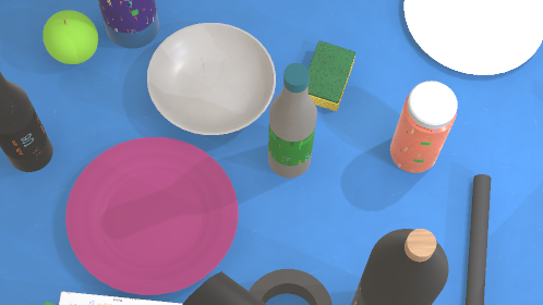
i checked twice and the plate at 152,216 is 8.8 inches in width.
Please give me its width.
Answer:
8.8 inches
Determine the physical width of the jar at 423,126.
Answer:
2.6 inches
